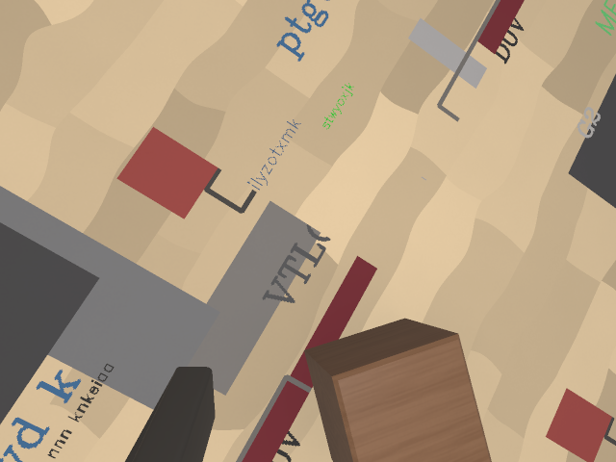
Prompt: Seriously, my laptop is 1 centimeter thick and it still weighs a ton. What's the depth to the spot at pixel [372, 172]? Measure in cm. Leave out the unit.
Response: 16

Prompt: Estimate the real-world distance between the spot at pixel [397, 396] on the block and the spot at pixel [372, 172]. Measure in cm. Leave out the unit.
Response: 8

